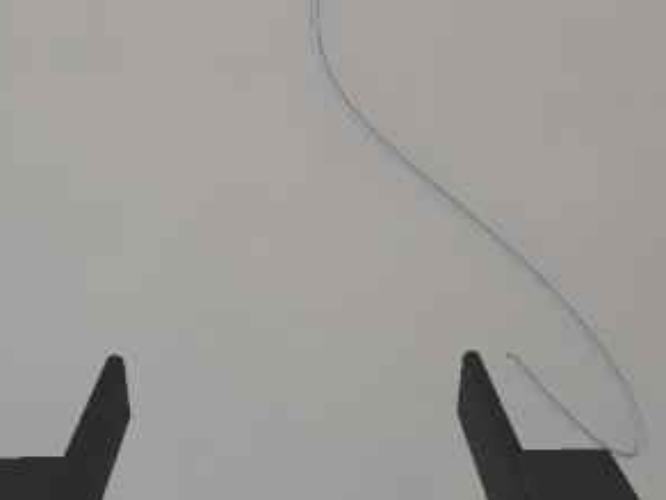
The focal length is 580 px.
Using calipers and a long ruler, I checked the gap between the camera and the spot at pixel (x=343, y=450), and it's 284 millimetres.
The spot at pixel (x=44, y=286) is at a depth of 239 millimetres.
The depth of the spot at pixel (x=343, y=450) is 284 millimetres.
